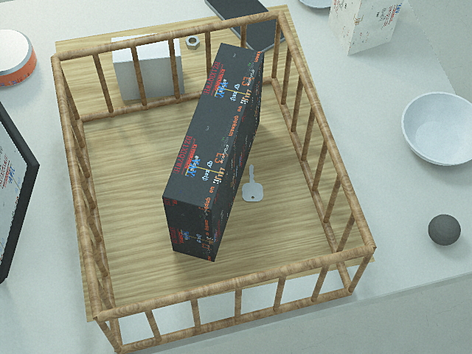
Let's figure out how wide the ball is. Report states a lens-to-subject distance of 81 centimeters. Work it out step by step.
Depth ≈ 81.0 cm (given)
Endpoints: (428, 230), (460, 230)
Size in the image = 460 - 428 = 32 px
Focal length ≈ 650 px
Real size = depth × size in the image / focal length = 81.0 × 32 / 650 = 4.0 cm
